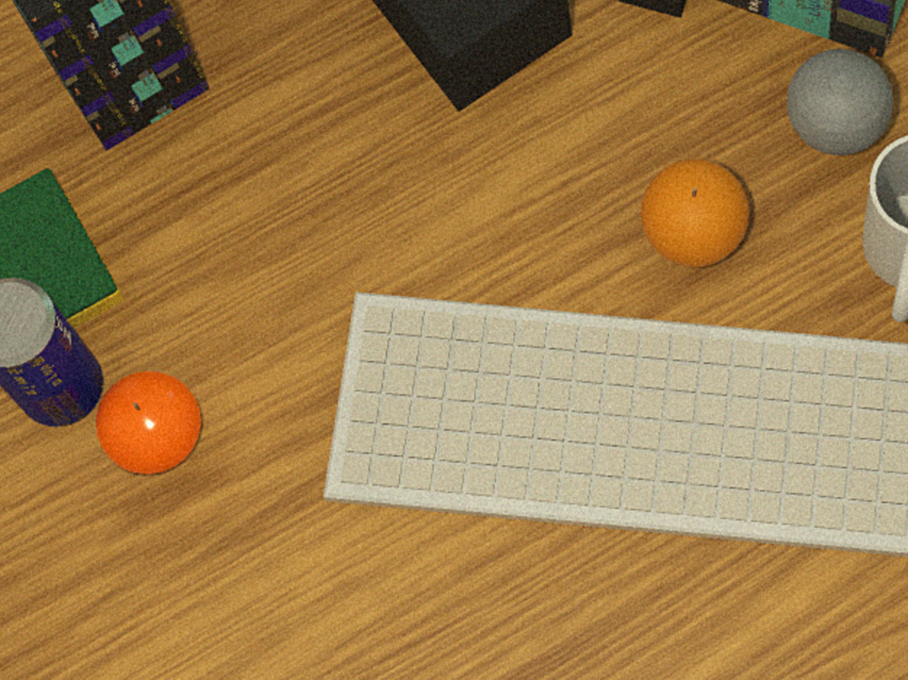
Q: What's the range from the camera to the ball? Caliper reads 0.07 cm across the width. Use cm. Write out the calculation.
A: 0.07 cm can't be right, so I'll go by the picture.
Real size ~ 6.5 cm
Opposite edges: (786, 102), (892, 102)
Size in pixels = 892 - 786 = 106 px
Focal length ~ 2660 px
Depth = focal length * real size / size in pixels = 2660 * 6.5 / 106 = 163.1 cm
